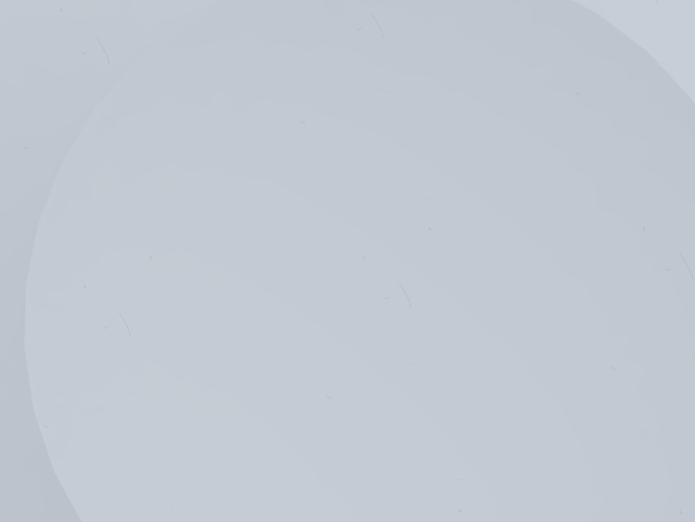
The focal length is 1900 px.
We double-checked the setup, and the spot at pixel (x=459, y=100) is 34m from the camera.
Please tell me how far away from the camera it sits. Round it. It looks closer to 0.35m, so I'd double-check that 34m.
